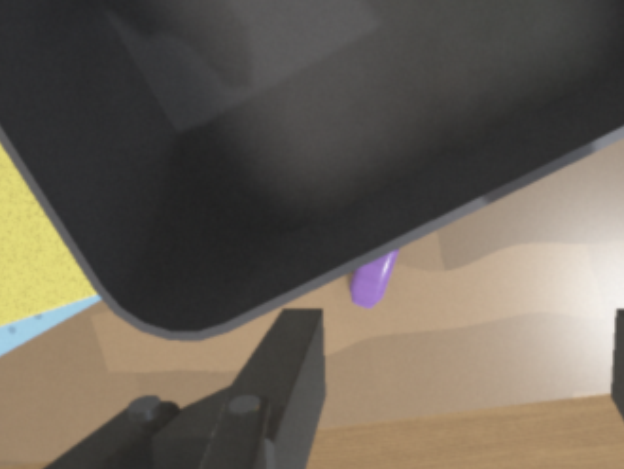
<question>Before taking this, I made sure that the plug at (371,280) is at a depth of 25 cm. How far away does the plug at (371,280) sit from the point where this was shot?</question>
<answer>The answer is 25 cm.</answer>
